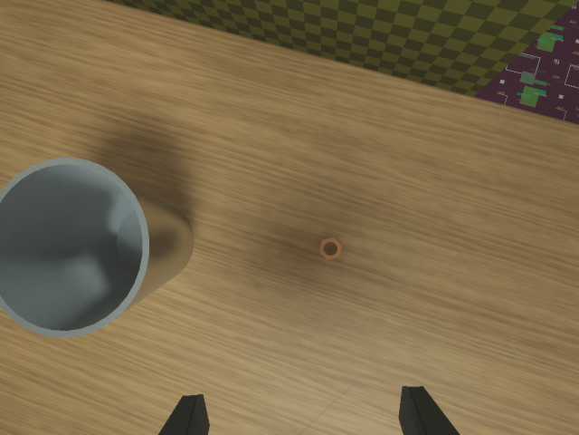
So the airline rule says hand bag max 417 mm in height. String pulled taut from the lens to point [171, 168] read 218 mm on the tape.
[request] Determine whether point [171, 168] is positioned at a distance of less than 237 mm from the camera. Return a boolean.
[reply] True
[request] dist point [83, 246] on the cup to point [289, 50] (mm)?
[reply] 158 mm
